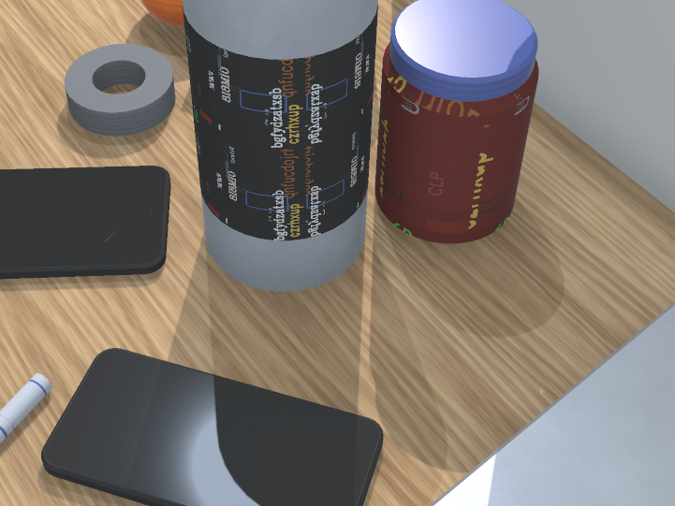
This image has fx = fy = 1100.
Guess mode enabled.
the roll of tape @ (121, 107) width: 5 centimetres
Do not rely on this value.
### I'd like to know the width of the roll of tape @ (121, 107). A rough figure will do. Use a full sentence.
For the roll of tape @ (121, 107), the width is 6 centimetres.

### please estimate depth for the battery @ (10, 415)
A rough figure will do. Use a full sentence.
Relative to the camera, the battery @ (10, 415) sits at a depth of 51 centimetres.

